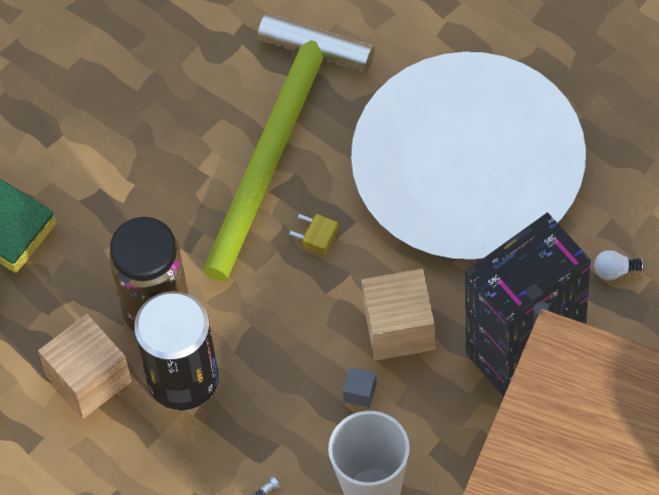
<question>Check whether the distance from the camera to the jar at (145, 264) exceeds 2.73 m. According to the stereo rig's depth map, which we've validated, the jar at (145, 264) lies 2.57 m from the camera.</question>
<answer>no</answer>
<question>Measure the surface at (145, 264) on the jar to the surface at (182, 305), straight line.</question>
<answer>0.05 m</answer>
